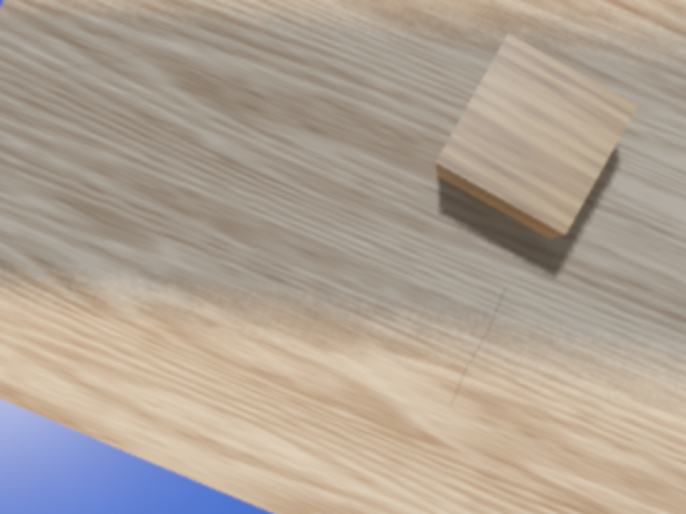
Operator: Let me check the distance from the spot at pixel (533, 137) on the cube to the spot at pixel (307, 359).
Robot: About 104 mm.
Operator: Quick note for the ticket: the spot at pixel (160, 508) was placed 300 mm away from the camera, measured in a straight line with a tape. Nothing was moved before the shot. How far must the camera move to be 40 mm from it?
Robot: 260 mm.
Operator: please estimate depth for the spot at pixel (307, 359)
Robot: About 294 mm.
